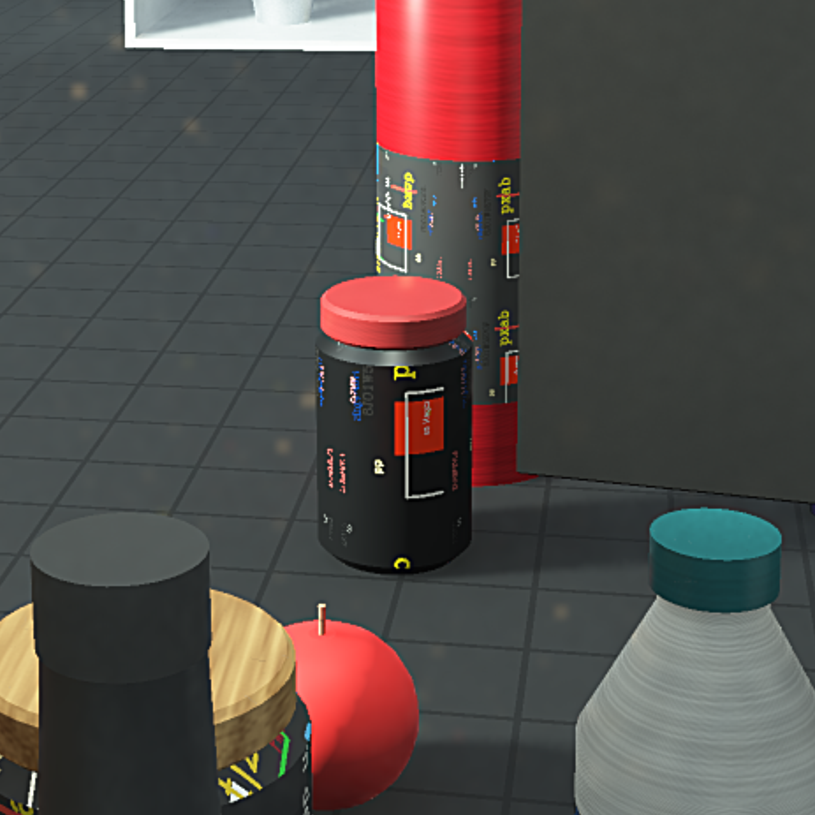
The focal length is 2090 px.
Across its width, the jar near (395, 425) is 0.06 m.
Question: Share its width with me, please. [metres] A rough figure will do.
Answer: 0.06 m.

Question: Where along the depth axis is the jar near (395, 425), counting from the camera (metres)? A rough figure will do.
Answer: 0.81 m.

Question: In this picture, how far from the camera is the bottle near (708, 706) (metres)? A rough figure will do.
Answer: 0.45 m.

